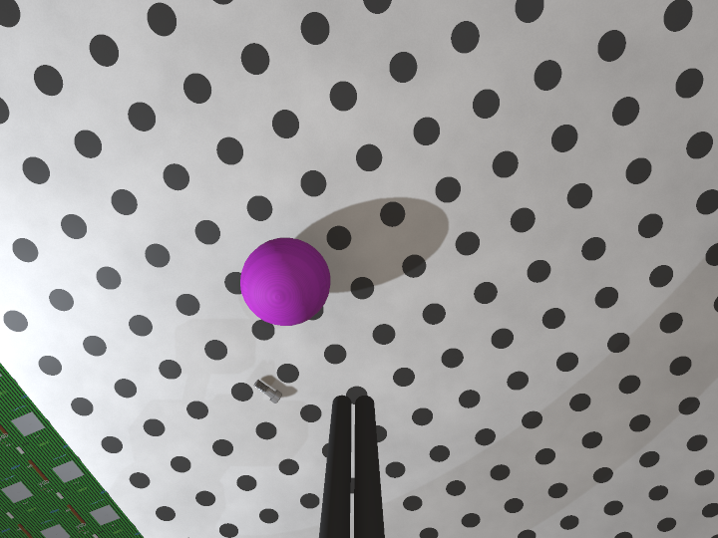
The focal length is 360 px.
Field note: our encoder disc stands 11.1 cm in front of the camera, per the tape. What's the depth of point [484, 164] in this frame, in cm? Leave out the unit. 24.1
